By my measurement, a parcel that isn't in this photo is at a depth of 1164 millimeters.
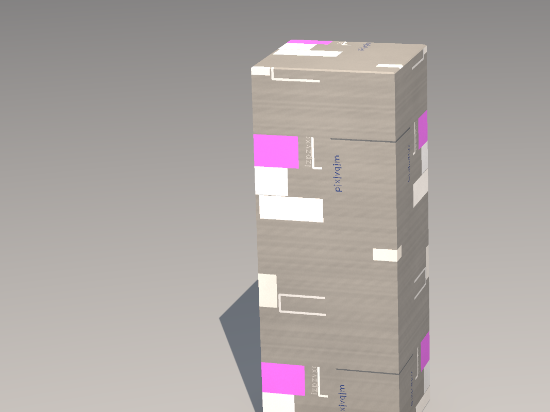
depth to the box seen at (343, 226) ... 1087 millimeters.
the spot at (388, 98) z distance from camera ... 1059 millimeters.
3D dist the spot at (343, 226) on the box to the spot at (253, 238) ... 398 millimeters.
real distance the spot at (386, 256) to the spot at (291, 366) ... 86 millimeters.
